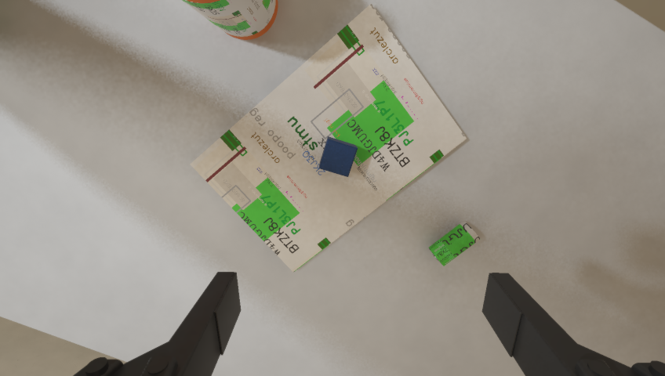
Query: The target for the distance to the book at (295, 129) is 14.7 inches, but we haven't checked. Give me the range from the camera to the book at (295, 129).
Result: About 12.9 inches.
